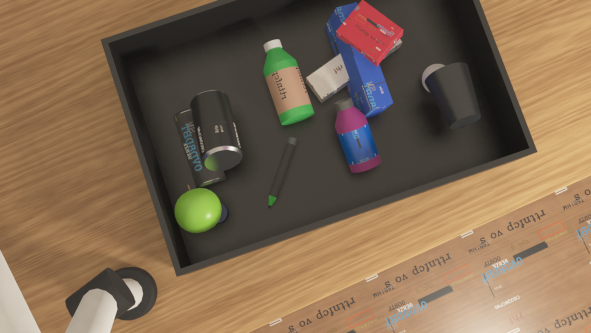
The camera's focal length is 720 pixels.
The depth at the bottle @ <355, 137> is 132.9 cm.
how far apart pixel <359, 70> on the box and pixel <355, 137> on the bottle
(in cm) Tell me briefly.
Straight line: 12.4 cm.

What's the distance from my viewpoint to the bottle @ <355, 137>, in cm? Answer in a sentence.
That's 132.9 cm.

